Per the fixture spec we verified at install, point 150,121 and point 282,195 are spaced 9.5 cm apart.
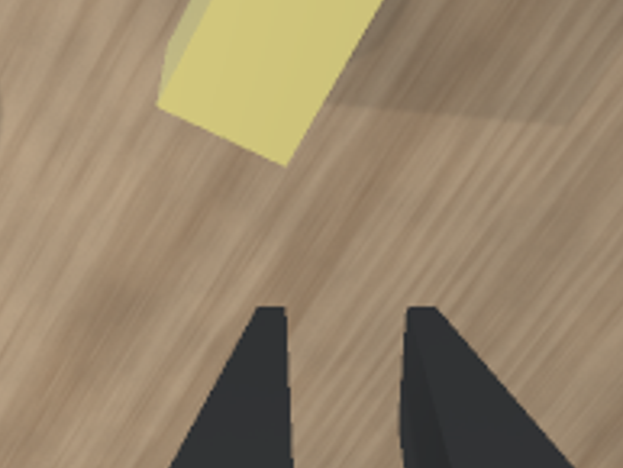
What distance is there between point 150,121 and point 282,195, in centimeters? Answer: 9.5 cm
